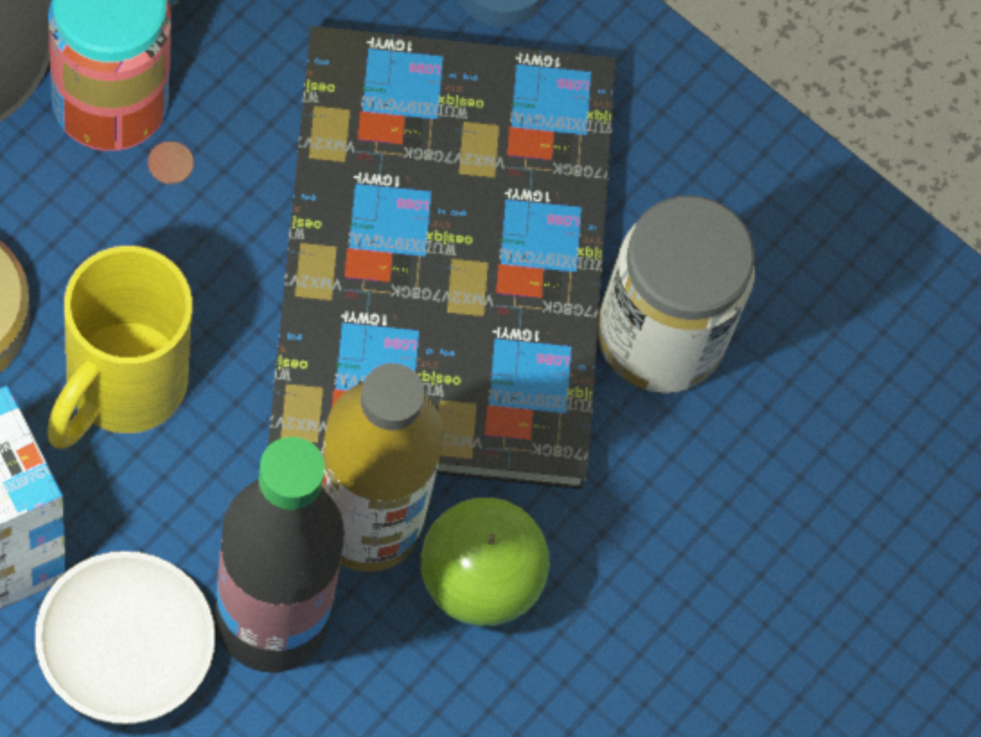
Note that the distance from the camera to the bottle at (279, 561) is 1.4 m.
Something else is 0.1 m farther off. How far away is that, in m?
1.5 m
